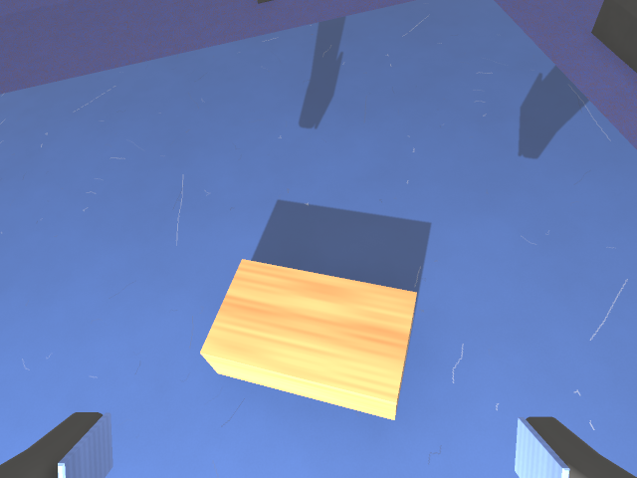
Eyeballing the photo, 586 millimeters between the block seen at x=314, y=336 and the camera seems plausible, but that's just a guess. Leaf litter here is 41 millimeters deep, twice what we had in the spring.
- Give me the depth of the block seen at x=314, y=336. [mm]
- 209 millimeters
